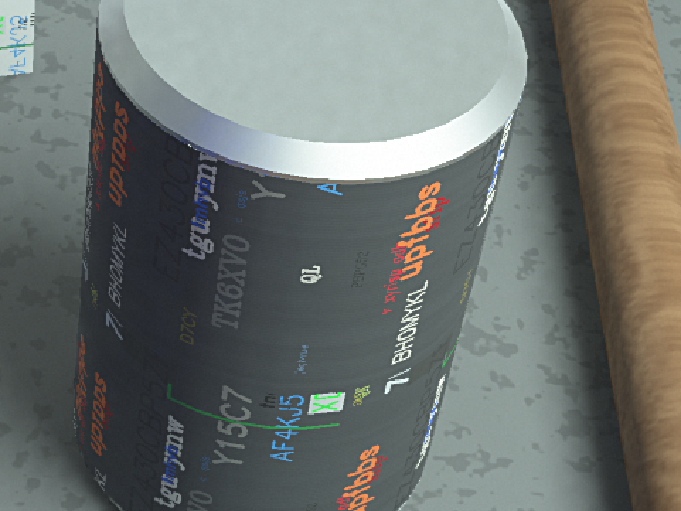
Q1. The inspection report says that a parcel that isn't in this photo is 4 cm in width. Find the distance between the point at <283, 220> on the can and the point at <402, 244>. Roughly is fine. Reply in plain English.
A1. roughly 2 cm

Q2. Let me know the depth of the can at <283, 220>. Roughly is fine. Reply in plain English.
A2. Around 31 cm.

